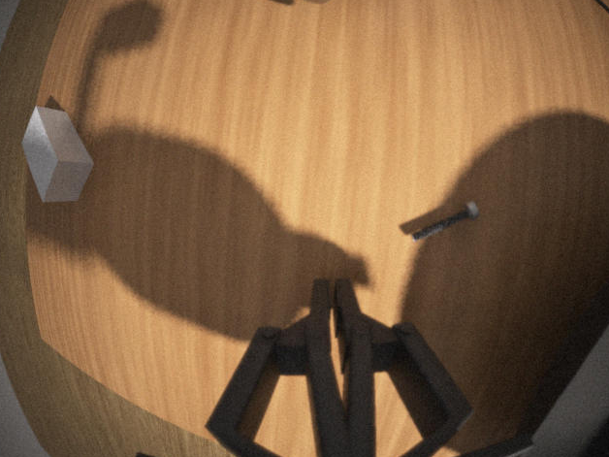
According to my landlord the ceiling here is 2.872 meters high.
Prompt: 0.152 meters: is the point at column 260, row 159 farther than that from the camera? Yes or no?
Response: No

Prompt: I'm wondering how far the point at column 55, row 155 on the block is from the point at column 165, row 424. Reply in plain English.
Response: Taking depth into account, the point at column 55, row 155 on the block and the point at column 165, row 424 are 1.778 meters apart.

